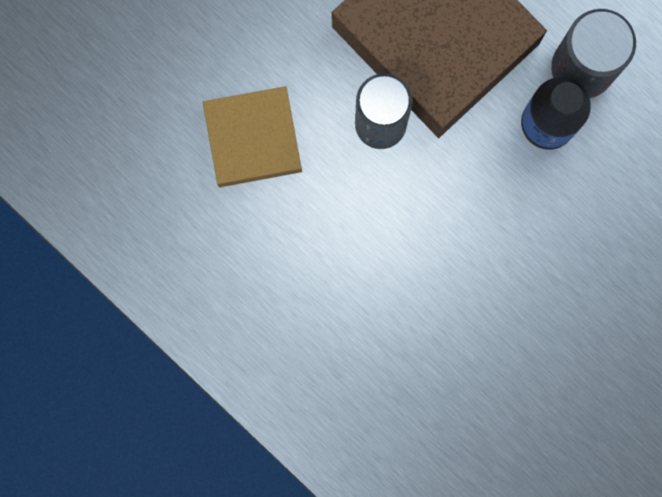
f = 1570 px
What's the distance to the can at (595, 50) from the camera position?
149 centimeters
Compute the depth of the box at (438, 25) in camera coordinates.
155 centimeters
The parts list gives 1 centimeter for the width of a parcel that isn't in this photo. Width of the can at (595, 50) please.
6 centimeters
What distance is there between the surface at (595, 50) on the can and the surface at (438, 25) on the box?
16 centimeters
